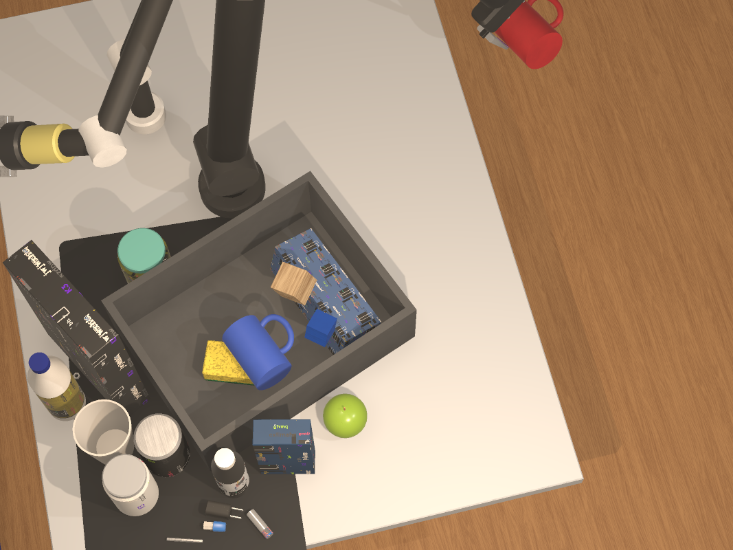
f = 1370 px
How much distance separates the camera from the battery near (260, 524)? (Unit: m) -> The camera sees the battery near (260, 524) at a depth of 2.13 m.
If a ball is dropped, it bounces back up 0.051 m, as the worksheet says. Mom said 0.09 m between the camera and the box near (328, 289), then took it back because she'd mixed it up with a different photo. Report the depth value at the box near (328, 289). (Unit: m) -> The camera is separated from the box near (328, 289) by 2.21 m.
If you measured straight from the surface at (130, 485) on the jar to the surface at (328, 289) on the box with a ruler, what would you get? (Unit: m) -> Straight-line distance, the surface at (130, 485) on the jar to the surface at (328, 289) on the box: 0.44 m.
